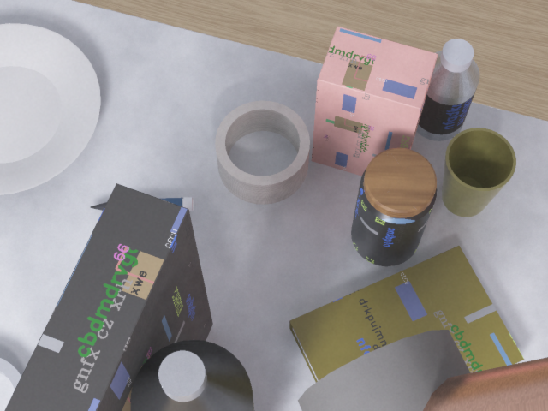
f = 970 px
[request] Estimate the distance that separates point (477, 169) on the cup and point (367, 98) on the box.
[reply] Roughly 7.3 inches.
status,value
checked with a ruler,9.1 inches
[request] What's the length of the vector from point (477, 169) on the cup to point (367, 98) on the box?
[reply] 9.1 inches.
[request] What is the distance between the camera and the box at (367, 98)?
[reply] Roughly 43.1 inches.
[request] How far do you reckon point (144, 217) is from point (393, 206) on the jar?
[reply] Roughly 12.7 inches.
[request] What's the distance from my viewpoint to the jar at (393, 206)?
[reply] Roughly 42.1 inches.
